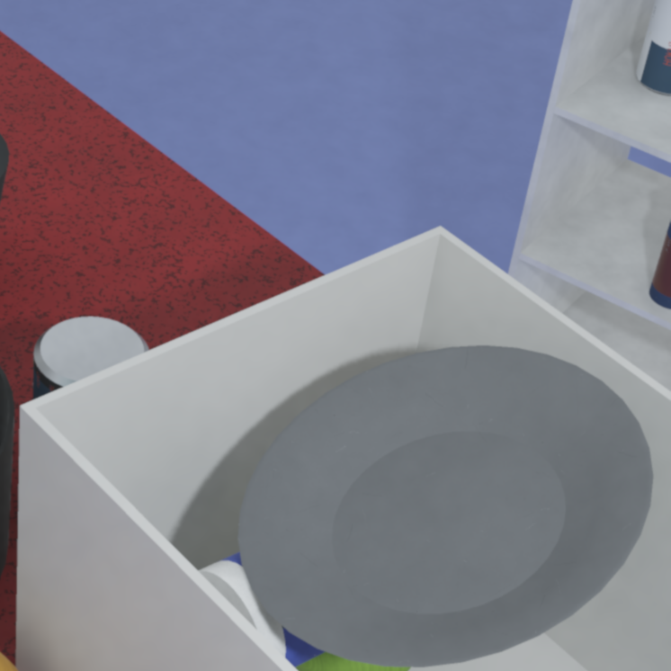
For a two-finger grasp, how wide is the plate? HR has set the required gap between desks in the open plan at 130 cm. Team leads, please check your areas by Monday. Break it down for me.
Distance ~ 91.7 cm
Opposite edges: (250, 584), (640, 428)
Size in pixels = sqrt((640 - 250)**2 + (584 - 428)**2) = 420 px
Focal length ~ 1790 px
True size = distance * size in pixels / focal length = 91.7 * 420 / 1790 = 21.5 cm
